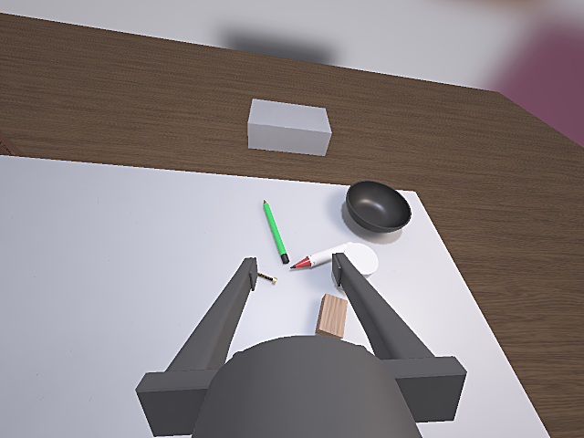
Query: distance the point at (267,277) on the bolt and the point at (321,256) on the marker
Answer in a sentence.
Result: The point at (267,277) on the bolt and the point at (321,256) on the marker are 92 mm apart.
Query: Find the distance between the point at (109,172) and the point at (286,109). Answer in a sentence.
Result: Between the point at (109,172) and the point at (286,109), the distance is 1935 mm.
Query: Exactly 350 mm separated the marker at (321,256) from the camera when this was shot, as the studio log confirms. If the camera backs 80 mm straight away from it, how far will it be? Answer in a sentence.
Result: Going by the figure you gave, it's 430 mm.
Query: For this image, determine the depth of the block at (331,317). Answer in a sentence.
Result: The camera sees the block at (331,317) at a depth of 287 mm.
